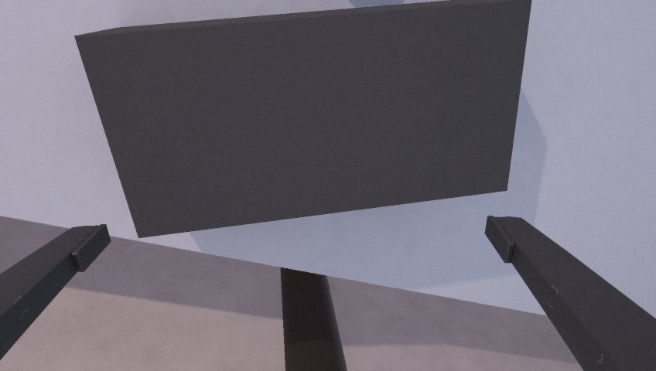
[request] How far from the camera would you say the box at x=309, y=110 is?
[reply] 234 millimeters
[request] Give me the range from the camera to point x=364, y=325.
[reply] 538 millimeters
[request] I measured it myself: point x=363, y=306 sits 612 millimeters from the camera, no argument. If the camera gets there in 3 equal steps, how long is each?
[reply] 204 millimeters
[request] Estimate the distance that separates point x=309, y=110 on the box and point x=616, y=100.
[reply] 283 millimeters
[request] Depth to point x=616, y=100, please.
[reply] 353 millimeters
